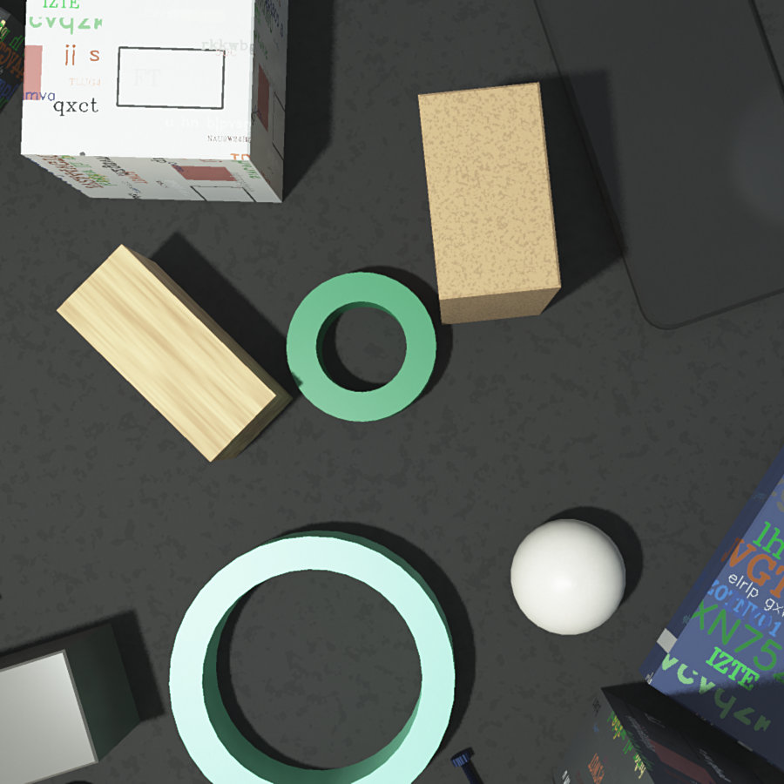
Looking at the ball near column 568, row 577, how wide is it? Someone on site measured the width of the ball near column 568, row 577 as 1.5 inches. 1.5 inches
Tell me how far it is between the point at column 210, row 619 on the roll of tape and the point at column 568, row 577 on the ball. about 4.9 inches
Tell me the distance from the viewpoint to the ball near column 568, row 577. about 15.1 inches
